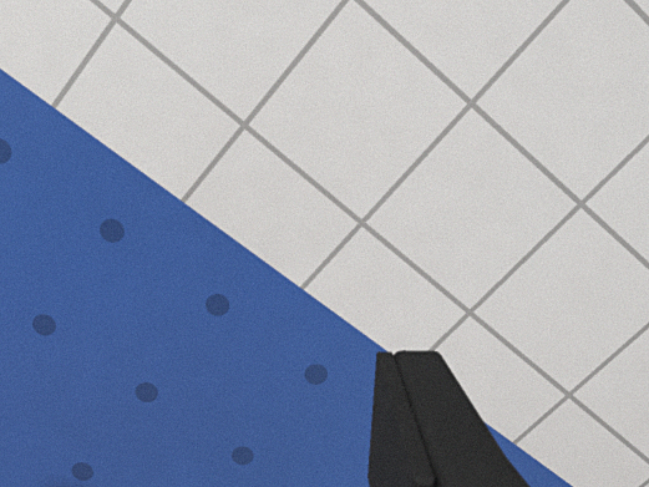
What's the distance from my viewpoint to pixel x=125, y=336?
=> 5.1 inches
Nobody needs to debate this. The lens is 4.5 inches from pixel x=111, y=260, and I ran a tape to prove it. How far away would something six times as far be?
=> 27 inches
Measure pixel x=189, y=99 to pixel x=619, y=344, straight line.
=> 3.6 inches
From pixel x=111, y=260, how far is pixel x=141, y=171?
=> 0.7 inches
